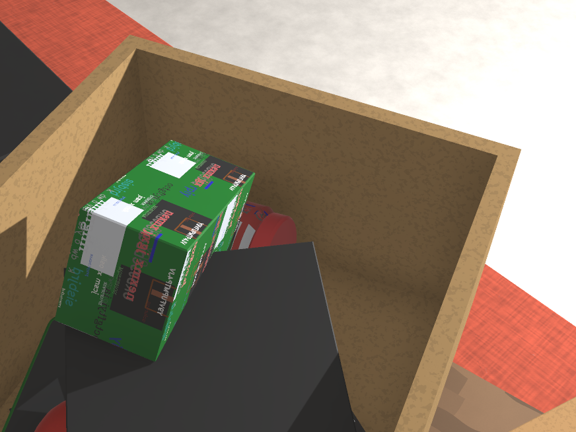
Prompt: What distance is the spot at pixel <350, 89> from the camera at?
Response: It's 77.5 inches away.

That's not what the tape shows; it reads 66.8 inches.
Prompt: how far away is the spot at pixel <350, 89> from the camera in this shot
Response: 66.8 inches, as you mentioned.

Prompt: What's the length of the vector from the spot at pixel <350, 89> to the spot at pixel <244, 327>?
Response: Straight line: 52.5 inches.

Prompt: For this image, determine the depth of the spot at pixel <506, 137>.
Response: 63.4 inches from the camera.

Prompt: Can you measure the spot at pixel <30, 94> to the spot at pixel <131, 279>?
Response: 15.1 inches

